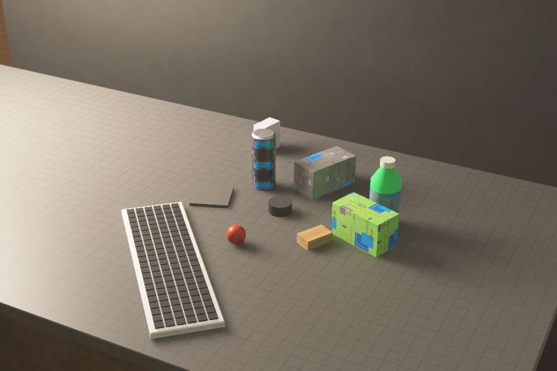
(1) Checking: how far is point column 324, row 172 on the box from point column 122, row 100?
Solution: Just about 0.7 m.
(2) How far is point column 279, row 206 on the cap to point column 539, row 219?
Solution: My estimate is 0.6 m.
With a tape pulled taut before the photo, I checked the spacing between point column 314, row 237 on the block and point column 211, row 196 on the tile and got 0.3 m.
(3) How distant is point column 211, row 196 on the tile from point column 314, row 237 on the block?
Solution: It's 0.3 m, as stated.
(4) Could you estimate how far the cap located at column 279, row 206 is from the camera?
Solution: The camera is 1.9 m from the cap located at column 279, row 206.
